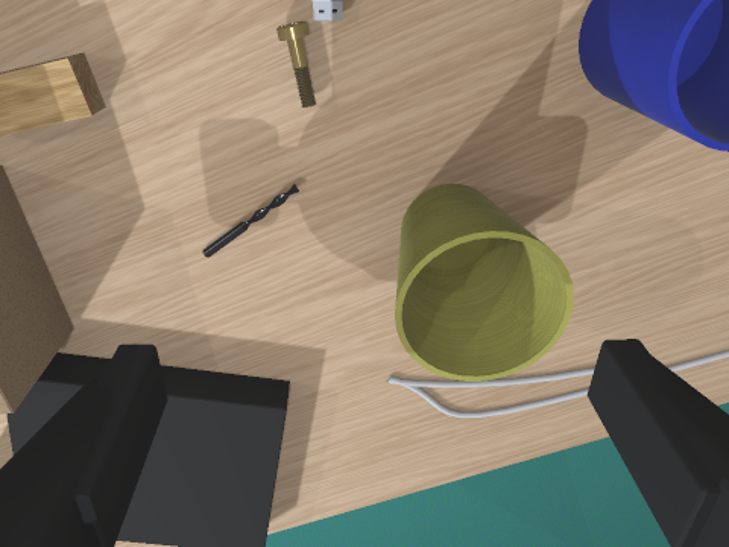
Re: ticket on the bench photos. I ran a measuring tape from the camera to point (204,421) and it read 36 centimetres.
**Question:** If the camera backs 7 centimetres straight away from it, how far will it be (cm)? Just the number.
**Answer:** 43

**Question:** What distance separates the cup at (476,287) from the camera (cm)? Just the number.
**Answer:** 32.2

